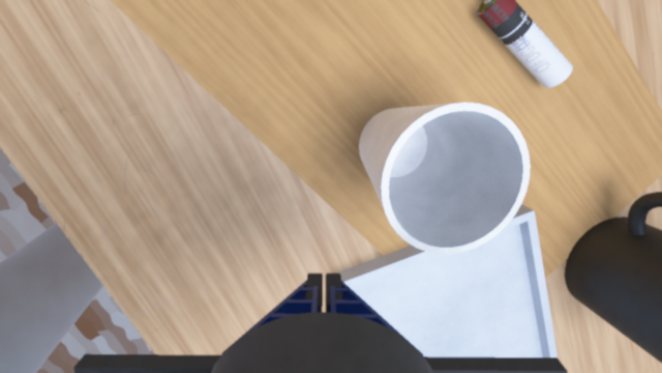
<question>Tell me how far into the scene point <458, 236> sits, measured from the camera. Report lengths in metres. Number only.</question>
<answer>0.176</answer>
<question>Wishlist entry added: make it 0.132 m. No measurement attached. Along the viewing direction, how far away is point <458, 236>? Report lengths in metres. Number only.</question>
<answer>0.176</answer>
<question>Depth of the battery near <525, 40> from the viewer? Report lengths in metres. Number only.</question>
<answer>0.217</answer>
